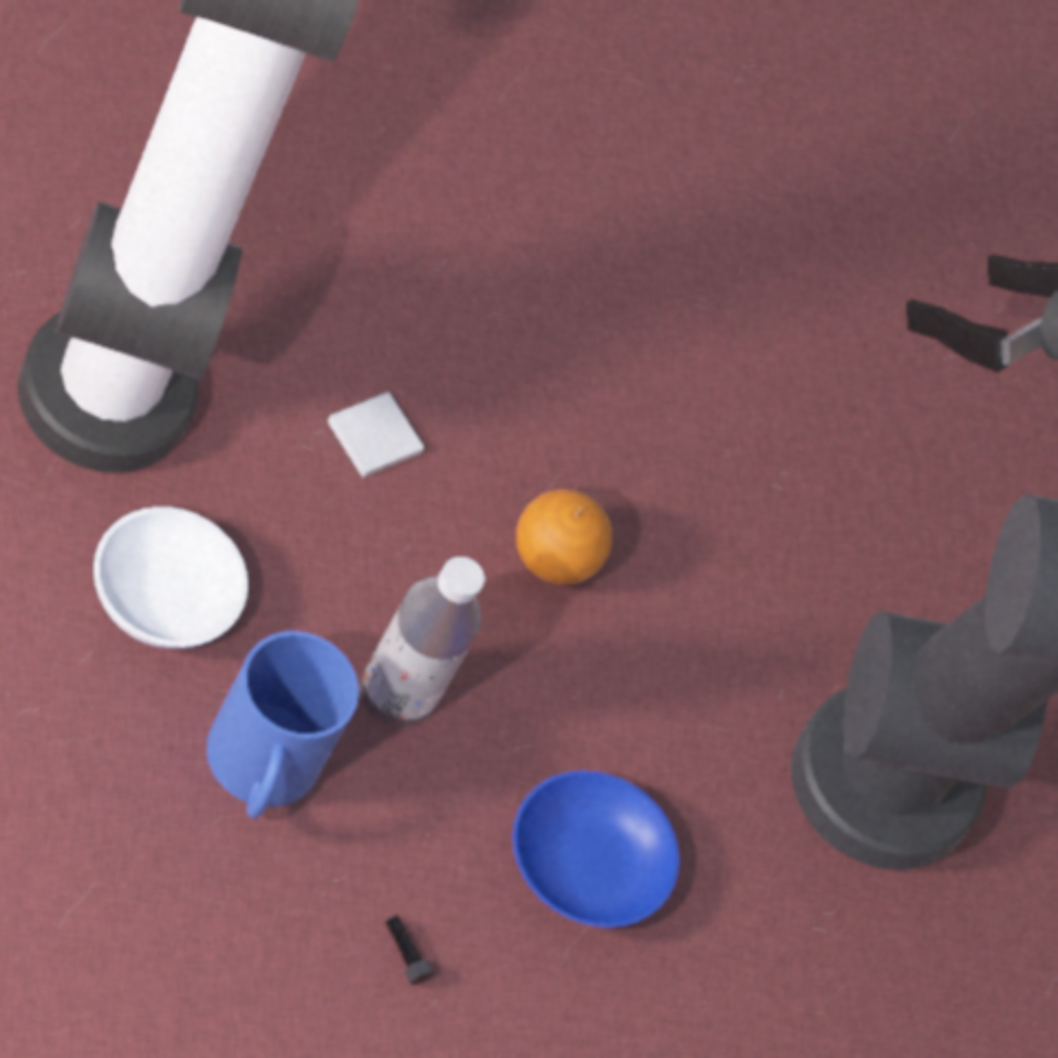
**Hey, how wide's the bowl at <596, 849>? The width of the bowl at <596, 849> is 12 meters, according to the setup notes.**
I think there's been a mix-up: it looks like 0.12 meters, not 12 meters.

